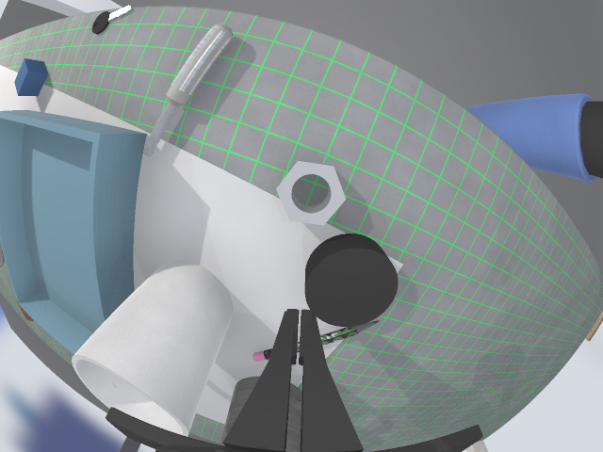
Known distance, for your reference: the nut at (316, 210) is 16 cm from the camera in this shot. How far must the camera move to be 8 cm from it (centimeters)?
8
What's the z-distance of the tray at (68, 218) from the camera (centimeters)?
17.8
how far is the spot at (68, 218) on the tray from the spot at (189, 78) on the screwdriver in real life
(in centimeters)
21.4
